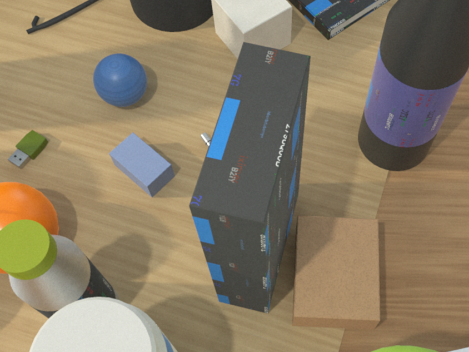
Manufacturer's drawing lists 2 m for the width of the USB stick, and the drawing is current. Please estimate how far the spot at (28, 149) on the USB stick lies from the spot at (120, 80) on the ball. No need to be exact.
9 centimetres
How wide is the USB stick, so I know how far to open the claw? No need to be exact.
It looks closer to 2 centimetres, so I'd double-check that 2 m.
